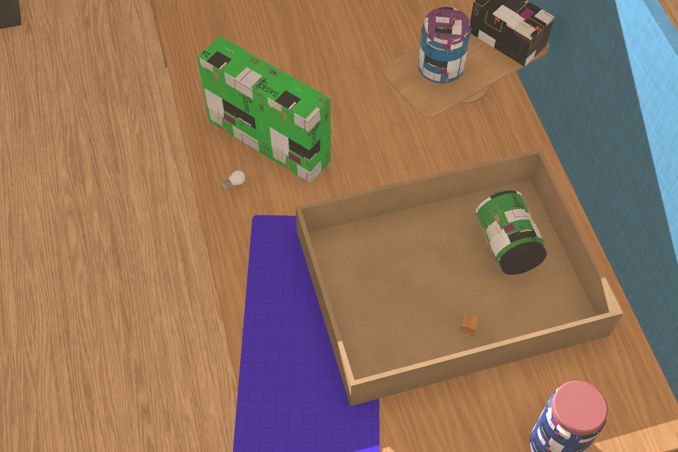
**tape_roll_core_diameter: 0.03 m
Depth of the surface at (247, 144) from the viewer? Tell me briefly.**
The depth of the surface at (247, 144) is 1.53 m.

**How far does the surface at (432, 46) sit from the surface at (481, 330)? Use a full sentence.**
The straight-line distance between the surface at (481, 330) and the surface at (432, 46) is 0.46 m.

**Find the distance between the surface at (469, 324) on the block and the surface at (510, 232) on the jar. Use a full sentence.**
The surface at (469, 324) on the block and the surface at (510, 232) on the jar are 0.15 m apart.

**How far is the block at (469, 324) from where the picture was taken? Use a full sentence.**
The z-distance from the camera to the block at (469, 324) is 1.32 m.

